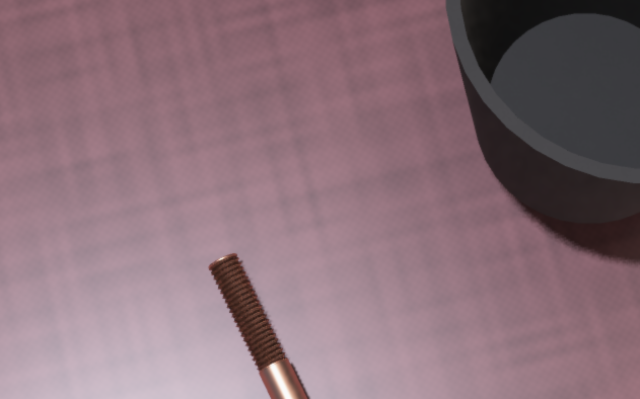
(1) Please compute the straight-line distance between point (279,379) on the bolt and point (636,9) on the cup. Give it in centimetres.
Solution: Roughly 12.6 cm.
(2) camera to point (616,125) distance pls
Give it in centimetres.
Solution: Roughly 49.7 cm.
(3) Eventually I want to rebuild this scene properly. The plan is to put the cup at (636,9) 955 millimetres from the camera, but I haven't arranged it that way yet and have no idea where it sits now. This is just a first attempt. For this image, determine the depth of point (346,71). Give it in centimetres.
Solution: Roughly 50.5 cm.
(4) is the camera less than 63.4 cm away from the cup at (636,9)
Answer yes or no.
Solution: Yes.
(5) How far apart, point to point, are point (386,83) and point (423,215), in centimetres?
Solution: Roughly 3.5 cm.
